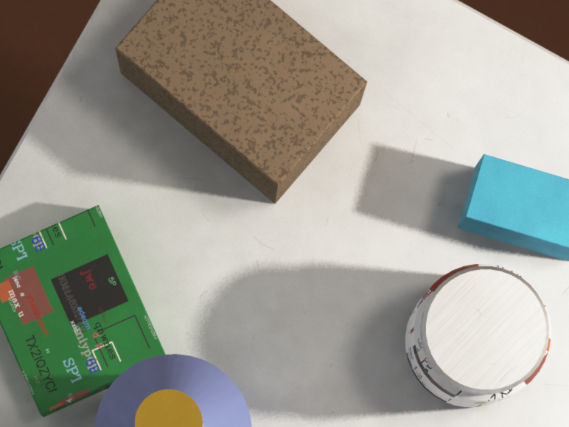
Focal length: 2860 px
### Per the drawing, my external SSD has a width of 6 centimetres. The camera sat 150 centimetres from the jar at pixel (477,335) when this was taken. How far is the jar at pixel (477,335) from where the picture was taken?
150 centimetres

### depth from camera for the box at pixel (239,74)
153 centimetres

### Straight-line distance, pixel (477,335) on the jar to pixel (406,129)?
16 centimetres

